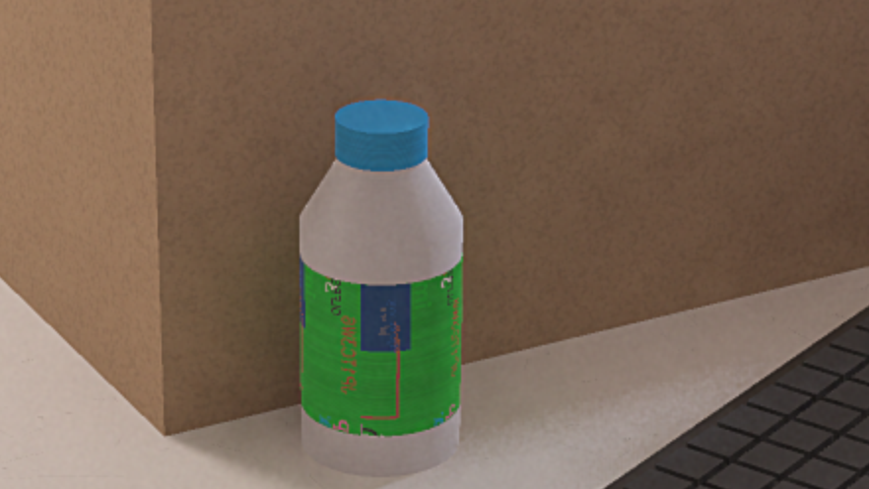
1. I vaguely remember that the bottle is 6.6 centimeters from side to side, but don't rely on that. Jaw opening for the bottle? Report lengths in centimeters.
5.3
